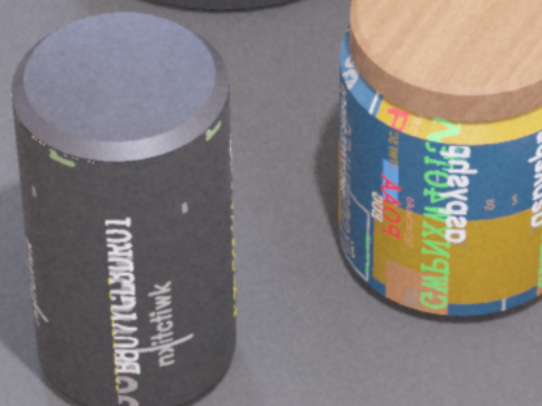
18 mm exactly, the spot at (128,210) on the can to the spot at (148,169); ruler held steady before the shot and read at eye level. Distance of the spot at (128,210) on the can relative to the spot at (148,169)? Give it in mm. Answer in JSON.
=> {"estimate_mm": 18}
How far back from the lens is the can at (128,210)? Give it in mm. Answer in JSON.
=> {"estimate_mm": 925}
